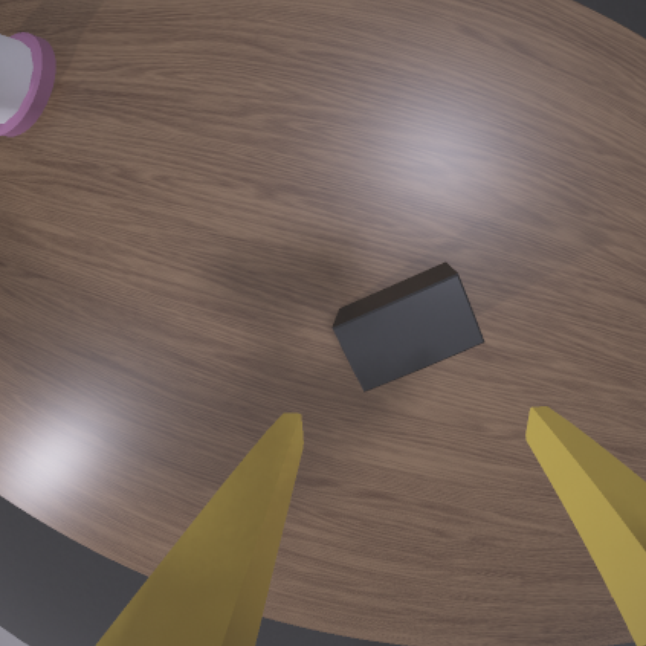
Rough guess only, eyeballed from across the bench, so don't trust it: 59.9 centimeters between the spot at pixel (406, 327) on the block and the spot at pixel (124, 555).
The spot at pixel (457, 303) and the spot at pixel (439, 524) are 20.6 centimeters apart.
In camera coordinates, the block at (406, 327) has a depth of 22.2 centimeters.
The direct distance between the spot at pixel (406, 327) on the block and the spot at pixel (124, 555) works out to 40.7 centimeters.
